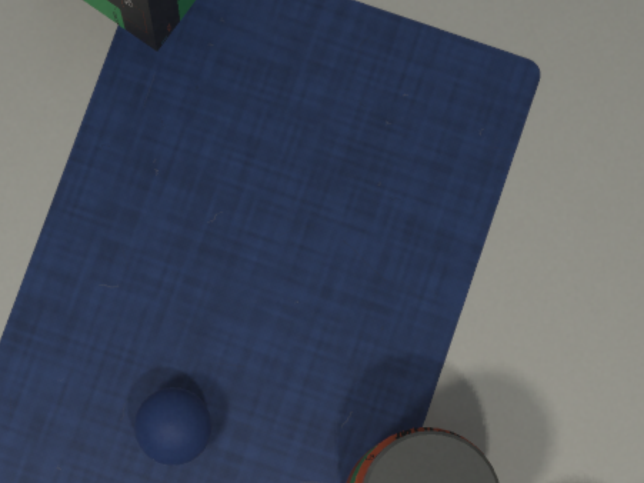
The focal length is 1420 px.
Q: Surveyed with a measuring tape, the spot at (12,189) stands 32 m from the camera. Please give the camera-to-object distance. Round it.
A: 32 m can't be right. It looks like about 32 inches.
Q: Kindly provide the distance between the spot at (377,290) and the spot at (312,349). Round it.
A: 2 inches
